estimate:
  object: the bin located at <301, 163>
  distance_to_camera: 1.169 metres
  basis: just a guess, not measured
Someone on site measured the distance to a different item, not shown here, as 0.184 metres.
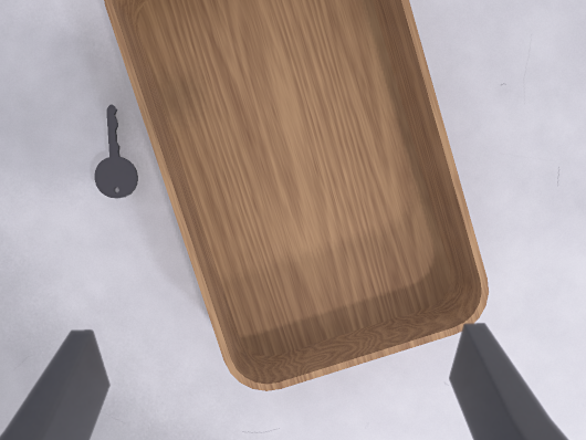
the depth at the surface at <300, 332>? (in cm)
31.6 cm
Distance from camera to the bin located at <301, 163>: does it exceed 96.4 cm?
no
